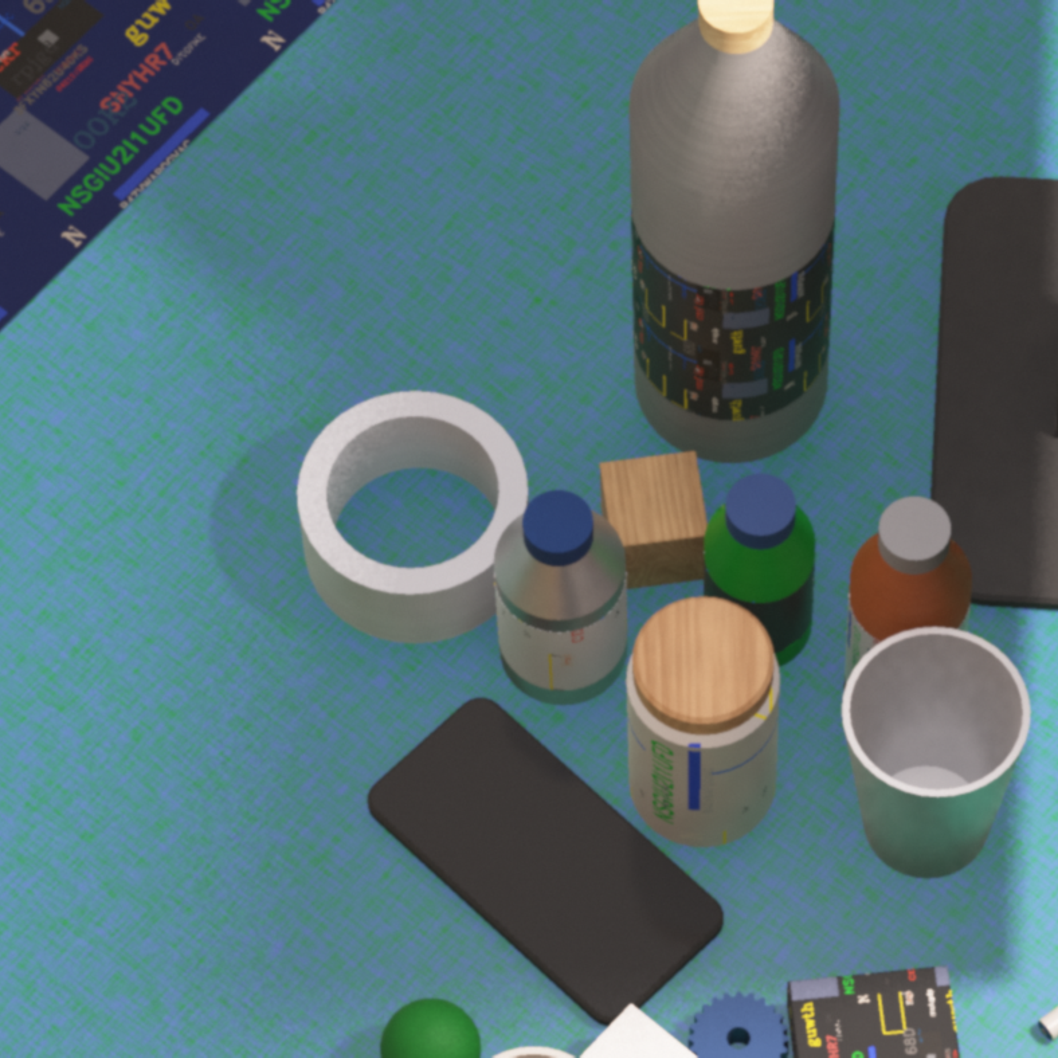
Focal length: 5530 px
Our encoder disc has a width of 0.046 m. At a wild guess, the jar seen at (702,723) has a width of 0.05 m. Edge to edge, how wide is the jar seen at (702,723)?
~0.06 m

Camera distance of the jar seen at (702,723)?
~2.29 m

